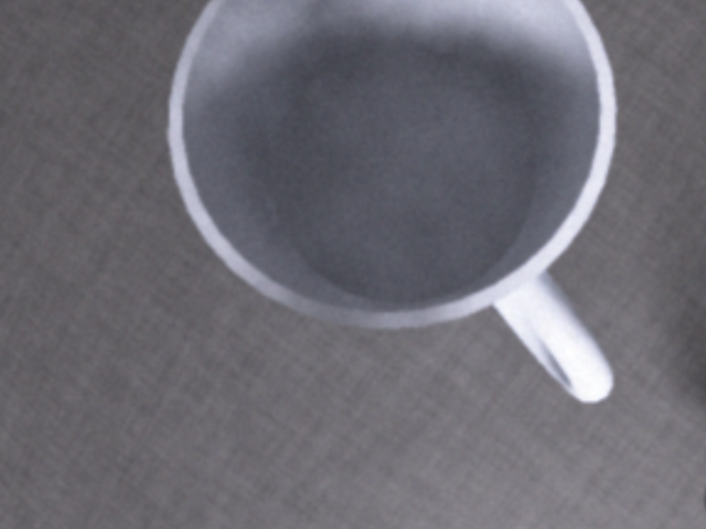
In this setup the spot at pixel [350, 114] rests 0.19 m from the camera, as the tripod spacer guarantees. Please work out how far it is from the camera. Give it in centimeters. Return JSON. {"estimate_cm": 19}
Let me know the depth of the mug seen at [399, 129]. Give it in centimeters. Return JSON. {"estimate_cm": 18.8}
